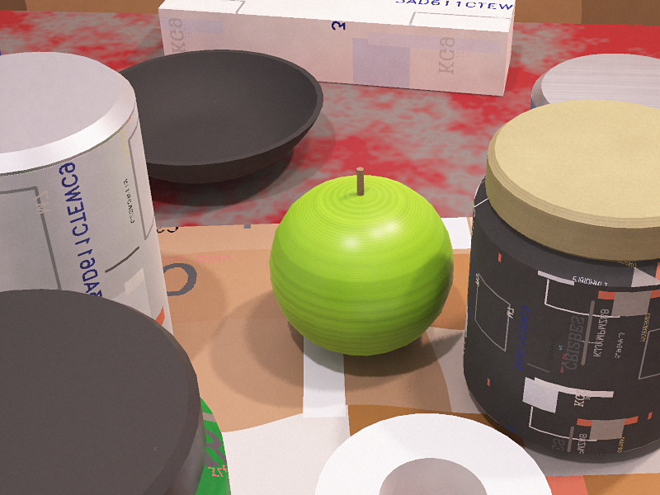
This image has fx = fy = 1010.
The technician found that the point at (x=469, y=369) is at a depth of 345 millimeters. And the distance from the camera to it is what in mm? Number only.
345
